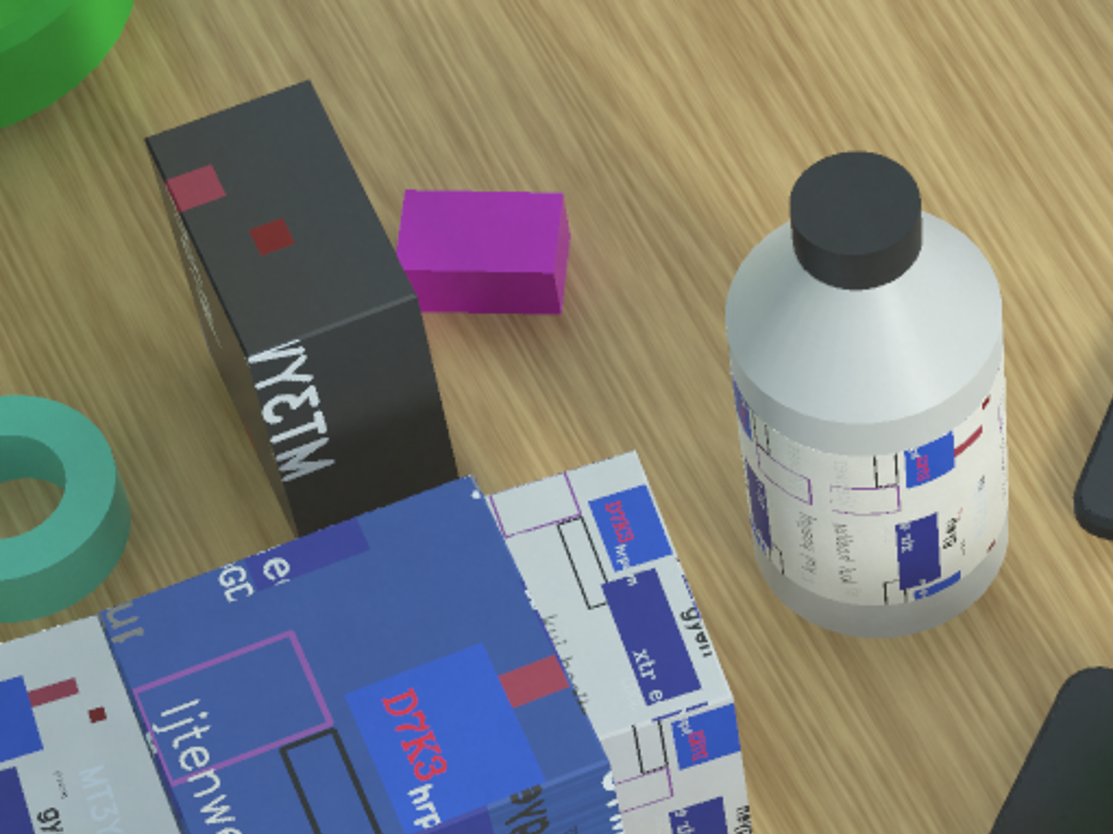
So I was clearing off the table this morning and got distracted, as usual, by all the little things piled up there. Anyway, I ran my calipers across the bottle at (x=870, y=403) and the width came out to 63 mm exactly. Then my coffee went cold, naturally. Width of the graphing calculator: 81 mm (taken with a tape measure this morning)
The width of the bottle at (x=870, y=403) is 63 mm.
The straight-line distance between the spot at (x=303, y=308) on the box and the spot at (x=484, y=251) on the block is 104 mm.
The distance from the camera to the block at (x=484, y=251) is 1073 mm.
